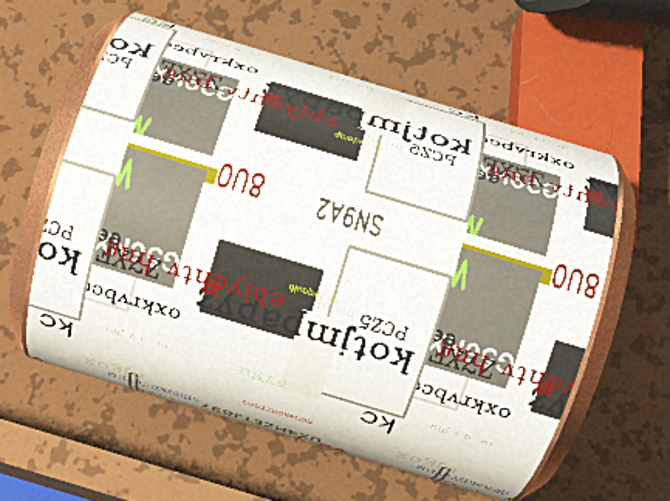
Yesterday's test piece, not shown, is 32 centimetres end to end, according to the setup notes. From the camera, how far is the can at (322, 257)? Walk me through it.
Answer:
Physical size ≈ 10.9 cm
Opposite edges: (37, 171), (610, 344)
Size in pixels = √((610 − 37)² + (344 − 171)²) = 599 px
Focal length ≈ 1420 px
Depth = focal length × physical size / size in pixels = 1420 × 10.9 / 599 = 25.8 cm
